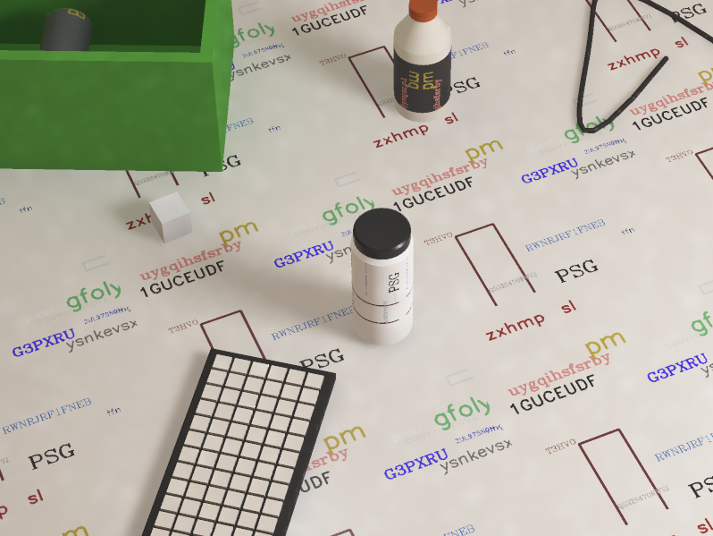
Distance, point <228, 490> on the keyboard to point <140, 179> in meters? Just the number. 0.42
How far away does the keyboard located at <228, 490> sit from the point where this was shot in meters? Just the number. 2.13
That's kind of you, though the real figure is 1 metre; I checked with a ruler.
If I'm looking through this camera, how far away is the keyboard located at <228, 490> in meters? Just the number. 1
